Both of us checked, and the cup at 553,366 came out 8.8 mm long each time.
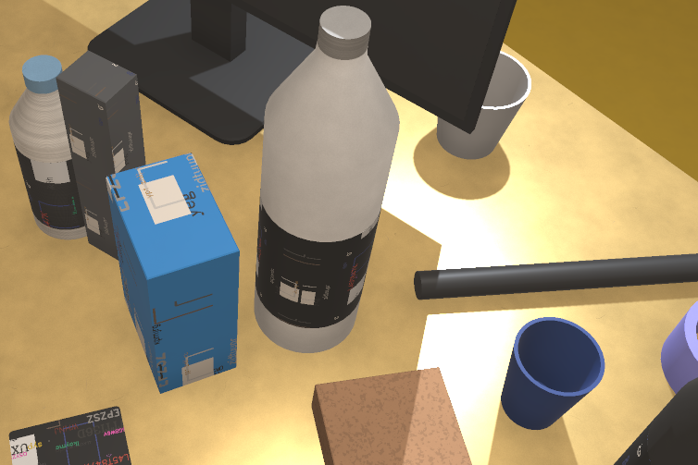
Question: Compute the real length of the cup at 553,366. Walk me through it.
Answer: 8.8 mm can't be right, so I'll go by the picture.
Distance ~ 67.4 cm
Opposite edges: (502, 405), (587, 332)
Span in the image = sqrt((587 - 502)**2 + (405 - 332)**2) = 112 px
Focal length ~ 880 px
True span = distance * span in the image / focal length = 67.4 * 112 / 880 = 8.6 cm
